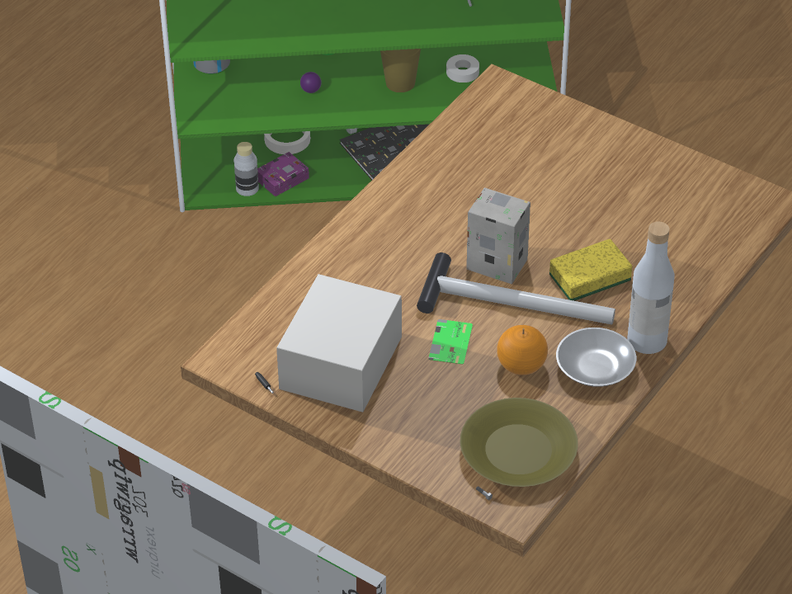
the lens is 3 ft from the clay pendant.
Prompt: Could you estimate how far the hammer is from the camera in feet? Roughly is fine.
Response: 11 ft

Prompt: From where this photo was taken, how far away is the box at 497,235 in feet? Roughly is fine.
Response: 11 ft

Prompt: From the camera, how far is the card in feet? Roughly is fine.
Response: 11 ft

